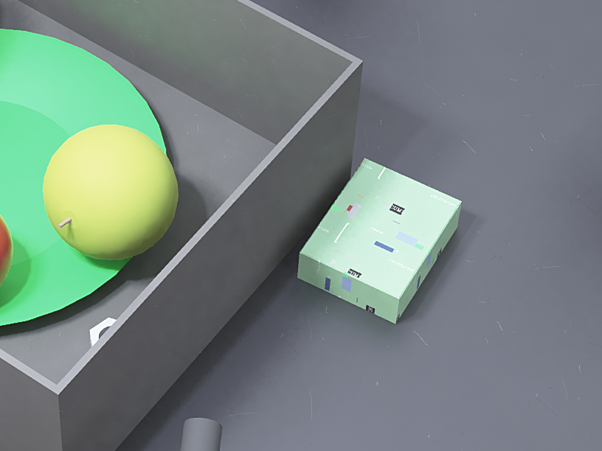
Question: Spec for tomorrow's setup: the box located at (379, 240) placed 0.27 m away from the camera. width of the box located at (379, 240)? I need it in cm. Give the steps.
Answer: Distance from the camera ≈ 133.1 cm
Edge pixels: (329, 207), (428, 270)
Size in the image = √((428 - 329)² + (270 - 207)²) = 117 px
Focal length ≈ 2120 px
True size = distance from the camera × size in the image / focal length = 133.1 × 117 / 2120 = 7.3 cm
